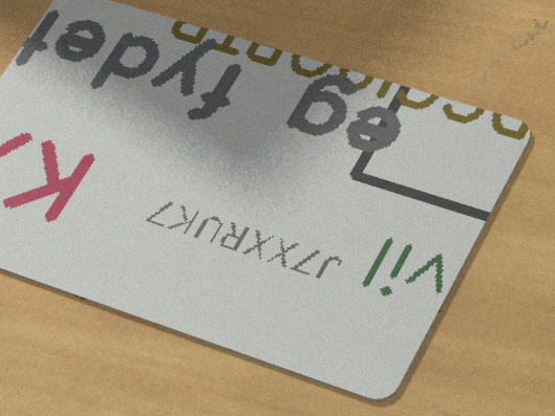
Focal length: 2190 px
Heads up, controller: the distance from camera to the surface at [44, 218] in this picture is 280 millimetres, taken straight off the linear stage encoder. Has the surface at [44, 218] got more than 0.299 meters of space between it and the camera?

No

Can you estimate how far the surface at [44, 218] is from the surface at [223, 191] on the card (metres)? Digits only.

0.023

